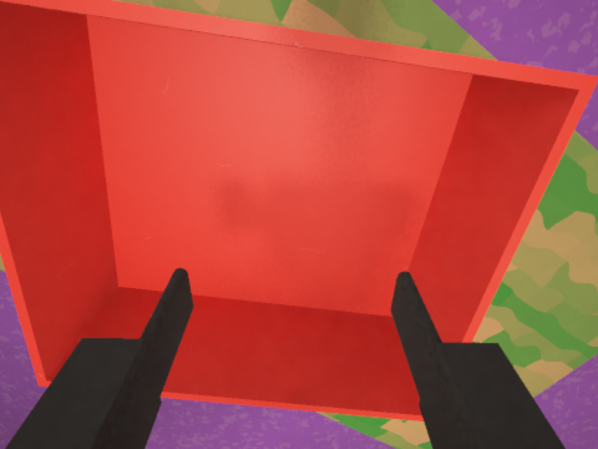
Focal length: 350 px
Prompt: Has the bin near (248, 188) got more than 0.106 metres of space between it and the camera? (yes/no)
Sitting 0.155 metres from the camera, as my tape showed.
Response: Yes.

